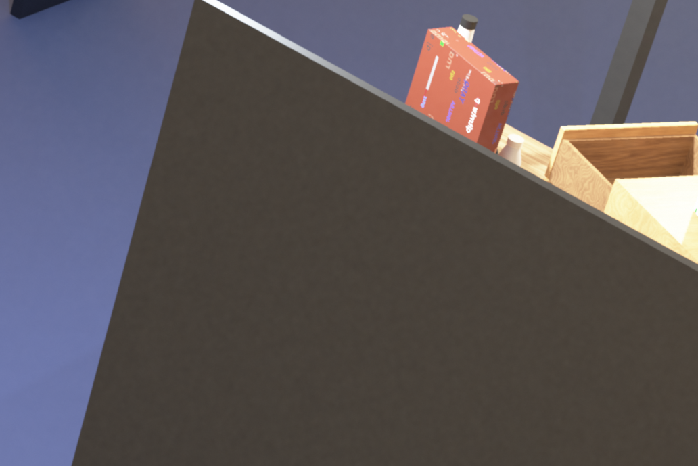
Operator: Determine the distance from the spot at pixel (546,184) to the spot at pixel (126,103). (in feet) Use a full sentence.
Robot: As the crow flies, the spot at pixel (546,184) to the spot at pixel (126,103) is 9.6 feet.
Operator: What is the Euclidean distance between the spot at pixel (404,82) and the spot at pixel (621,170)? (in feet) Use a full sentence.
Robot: The 3D distance between the spot at pixel (404,82) and the spot at pixel (621,170) comes to 7.8 feet.
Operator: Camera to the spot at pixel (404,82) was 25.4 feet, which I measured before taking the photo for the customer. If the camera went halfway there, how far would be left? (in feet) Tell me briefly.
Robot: That would be 12.7 feet.
